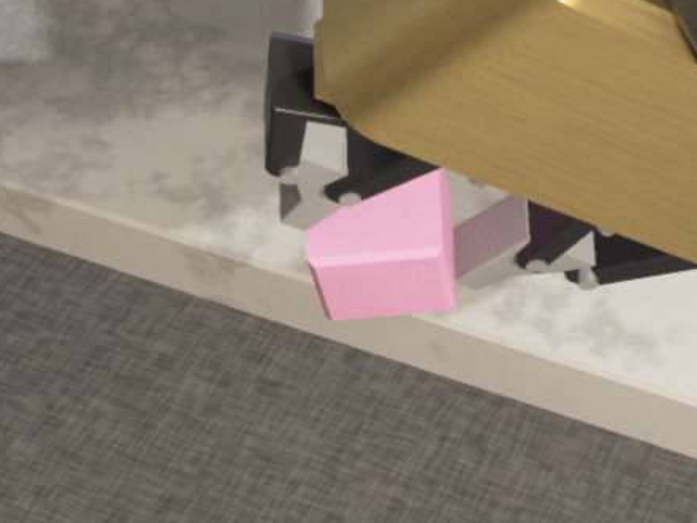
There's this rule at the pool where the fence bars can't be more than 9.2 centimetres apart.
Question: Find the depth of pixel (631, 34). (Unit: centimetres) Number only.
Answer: 41.2

